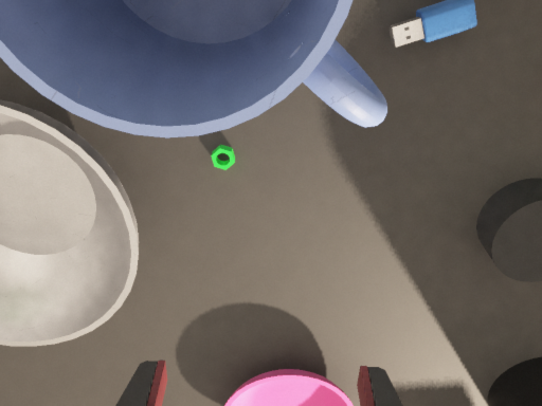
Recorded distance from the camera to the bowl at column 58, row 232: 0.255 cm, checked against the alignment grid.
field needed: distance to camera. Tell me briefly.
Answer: About 0.255 meters, going by the photo. Is 0.255 cm a typo?
